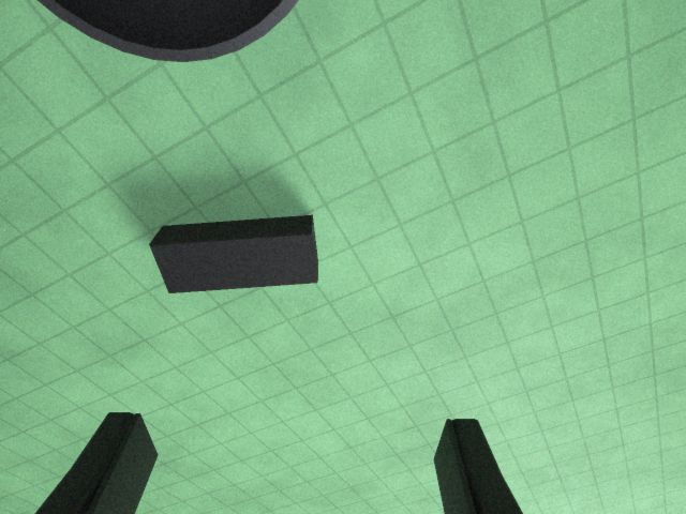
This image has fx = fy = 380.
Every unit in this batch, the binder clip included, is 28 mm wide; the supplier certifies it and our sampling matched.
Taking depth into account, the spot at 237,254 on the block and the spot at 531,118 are 130 mm apart.
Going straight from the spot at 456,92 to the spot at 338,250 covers 83 mm.
